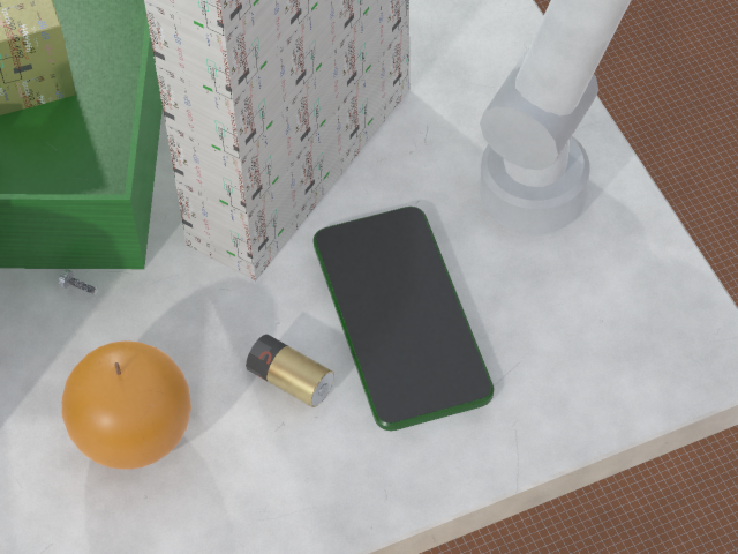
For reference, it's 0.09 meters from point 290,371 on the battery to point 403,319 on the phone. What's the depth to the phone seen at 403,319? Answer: 1.3 meters
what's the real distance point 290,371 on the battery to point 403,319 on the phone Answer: 0.09 meters
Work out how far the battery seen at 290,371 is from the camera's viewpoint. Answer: 1.26 meters
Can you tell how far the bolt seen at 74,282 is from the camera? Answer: 1.32 meters
